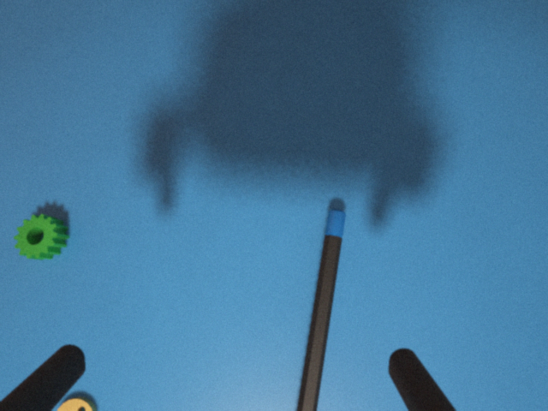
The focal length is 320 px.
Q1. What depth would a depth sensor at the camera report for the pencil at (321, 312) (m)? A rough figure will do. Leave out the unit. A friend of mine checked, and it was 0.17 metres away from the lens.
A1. 0.17

